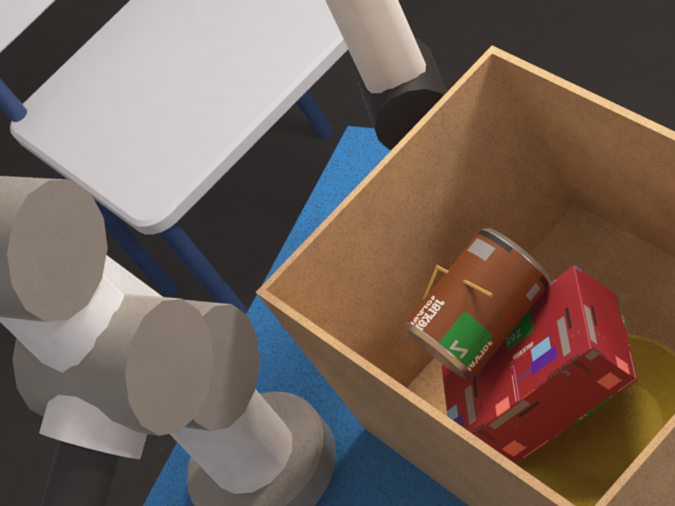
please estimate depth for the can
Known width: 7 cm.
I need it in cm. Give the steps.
Real span = 7.0 cm (from the question)
Edge pixels: (444, 275), (512, 330)
Apparent span = √((512 − 444)² + (330 − 275)²) = 87 px
Focal length ≈ 1820 px
Distance from the camera = focal length × real span / apparent span = 1820 × 7.0 / 87 = 146.4 cm
